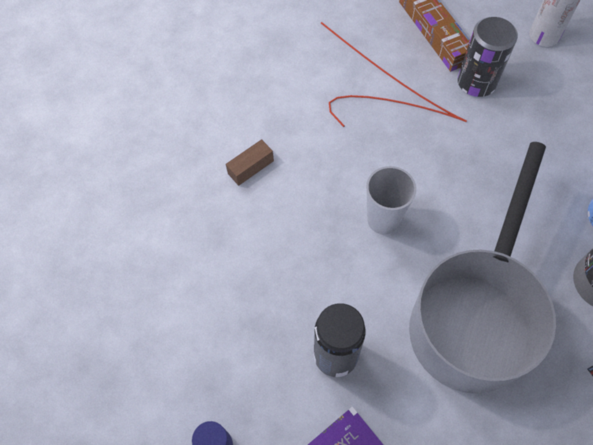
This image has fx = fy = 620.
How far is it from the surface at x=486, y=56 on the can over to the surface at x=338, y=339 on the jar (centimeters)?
50.8 centimeters.

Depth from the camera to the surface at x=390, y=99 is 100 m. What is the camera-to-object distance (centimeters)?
That 100 m doesn't fit this picture. I'd estimate 103 centimeters.

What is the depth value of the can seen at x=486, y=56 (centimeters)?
94.2 centimeters.

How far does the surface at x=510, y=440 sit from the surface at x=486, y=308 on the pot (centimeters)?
17.5 centimeters.

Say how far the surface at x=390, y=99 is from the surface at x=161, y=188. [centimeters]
40 centimeters.

